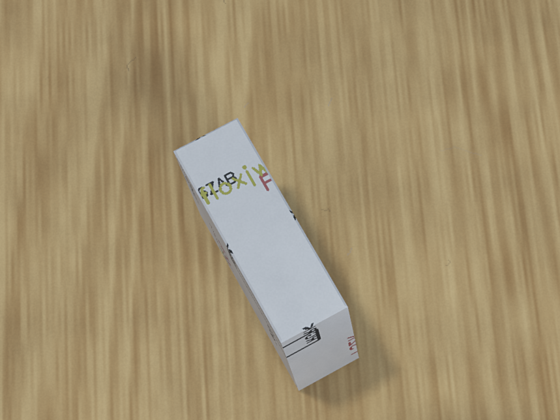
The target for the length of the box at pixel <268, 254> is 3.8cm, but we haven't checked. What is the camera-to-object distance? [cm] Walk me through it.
Physical span: about 10.6 cm
Endpoints: (204, 136), (335, 370)
Span in the image = sqrt((335 - 204)^2 + (370 - 136)^2) = 268 px
Focal length: about 1540 px
Depth = focal length * physical span / span in the image = 1540 * 10.6 / 268 = 60.9 cm
